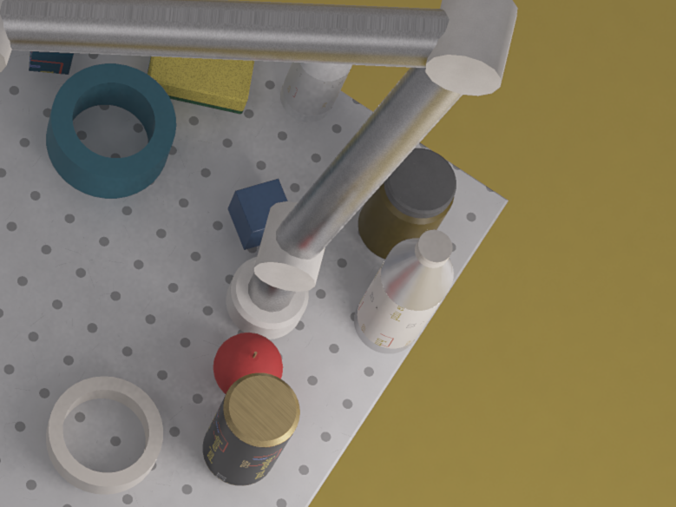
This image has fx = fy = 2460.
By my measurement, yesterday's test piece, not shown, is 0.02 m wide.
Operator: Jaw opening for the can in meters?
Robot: 0.06
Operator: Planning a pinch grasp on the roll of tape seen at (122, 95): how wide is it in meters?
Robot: 0.11
